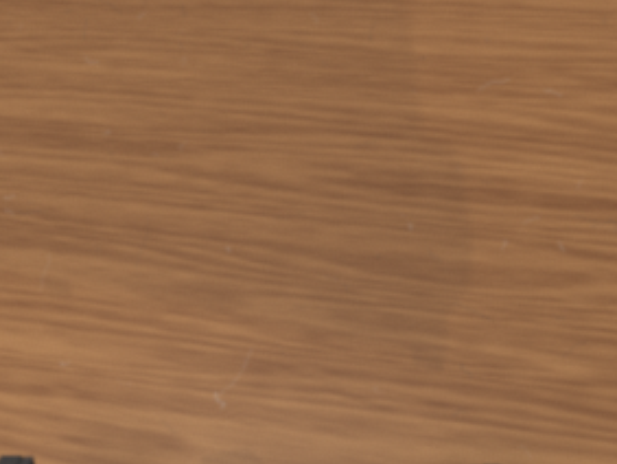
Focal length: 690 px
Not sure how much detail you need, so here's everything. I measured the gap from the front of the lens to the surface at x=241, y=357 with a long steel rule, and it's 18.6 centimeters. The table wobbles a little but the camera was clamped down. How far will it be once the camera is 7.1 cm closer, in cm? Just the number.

11.5

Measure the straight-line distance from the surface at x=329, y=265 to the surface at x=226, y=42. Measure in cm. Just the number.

8.8

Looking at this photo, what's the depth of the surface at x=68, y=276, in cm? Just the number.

20

